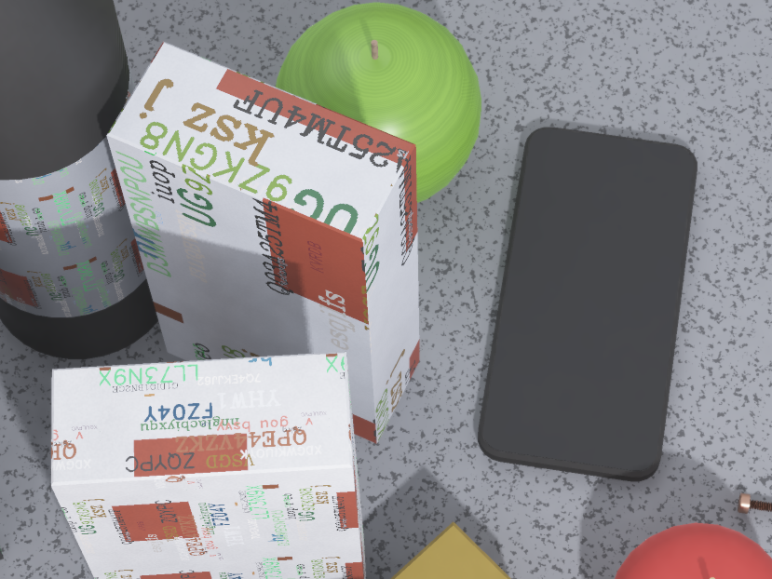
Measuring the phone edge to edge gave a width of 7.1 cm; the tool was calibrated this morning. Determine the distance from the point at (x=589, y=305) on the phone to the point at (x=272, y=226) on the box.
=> Approximately 19.4 cm
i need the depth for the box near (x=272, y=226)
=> Approximately 70.6 cm
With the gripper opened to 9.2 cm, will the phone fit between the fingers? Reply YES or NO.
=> YES
